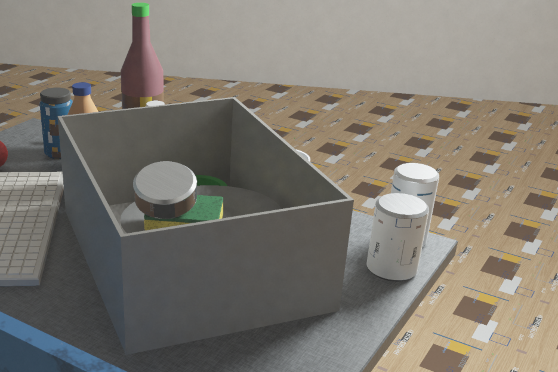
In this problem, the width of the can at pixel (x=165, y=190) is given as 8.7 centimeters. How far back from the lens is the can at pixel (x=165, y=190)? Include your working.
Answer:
True span = 8.7 cm (as stated)
Opposite edges: (133, 190), (196, 190)
Span in the image = 196 - 133 = 63 px
Focal length ≈ 750 px
Distance = focal length × true span / span in the image = 750 × 8.7 / 63 = 103.6 cm
